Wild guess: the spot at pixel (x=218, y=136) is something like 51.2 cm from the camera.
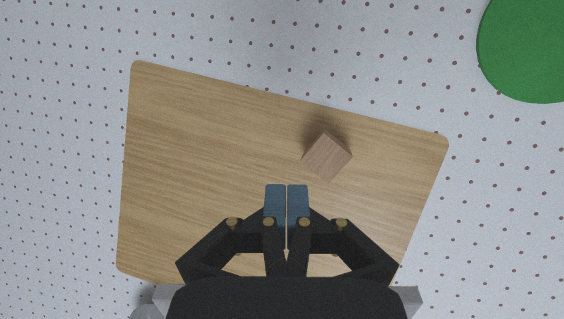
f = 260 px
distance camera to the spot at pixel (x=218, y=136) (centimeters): 26.1
